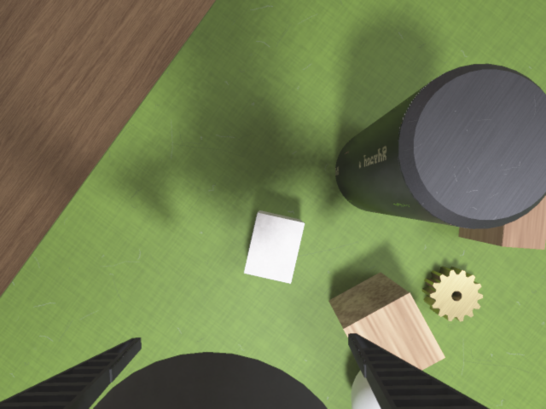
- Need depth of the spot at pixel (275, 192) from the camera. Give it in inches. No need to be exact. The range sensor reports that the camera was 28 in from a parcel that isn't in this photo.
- Its depth is about 9 in.
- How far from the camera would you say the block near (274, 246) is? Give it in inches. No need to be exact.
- Roughly 8 in.
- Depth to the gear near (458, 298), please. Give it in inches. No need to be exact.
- That's 9 in.
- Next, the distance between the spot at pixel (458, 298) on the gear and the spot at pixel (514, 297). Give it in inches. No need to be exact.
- Around 2 in.
